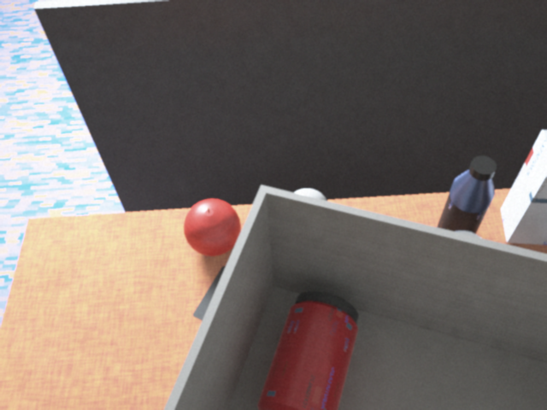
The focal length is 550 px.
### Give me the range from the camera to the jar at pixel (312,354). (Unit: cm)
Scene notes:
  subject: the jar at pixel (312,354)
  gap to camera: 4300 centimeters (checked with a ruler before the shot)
That 4300 centimeters doesn't fit this picture. I'd estimate 61.1 centimeters.

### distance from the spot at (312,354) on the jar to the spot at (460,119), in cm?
Around 79.7 centimeters

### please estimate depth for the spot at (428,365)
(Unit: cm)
Around 68.8 centimeters

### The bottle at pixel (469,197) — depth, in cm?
Around 69.3 centimeters

